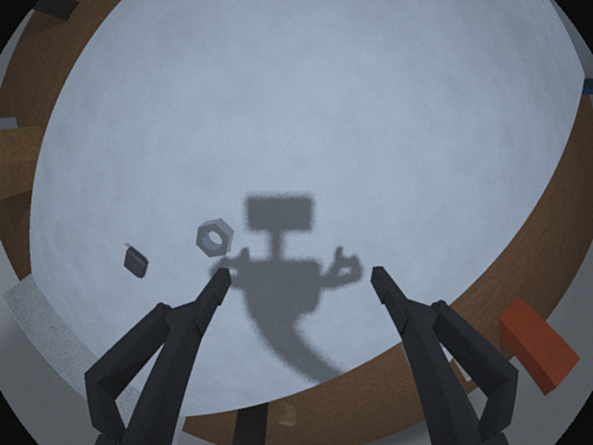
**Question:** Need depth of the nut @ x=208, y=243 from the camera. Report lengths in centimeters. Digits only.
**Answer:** 19.7

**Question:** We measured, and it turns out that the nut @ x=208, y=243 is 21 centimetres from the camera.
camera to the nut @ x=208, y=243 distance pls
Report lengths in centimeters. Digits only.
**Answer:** 21

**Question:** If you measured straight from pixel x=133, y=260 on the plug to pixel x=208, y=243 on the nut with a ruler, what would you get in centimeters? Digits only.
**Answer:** 12.2

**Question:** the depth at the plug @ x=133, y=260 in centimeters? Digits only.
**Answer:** 21.5

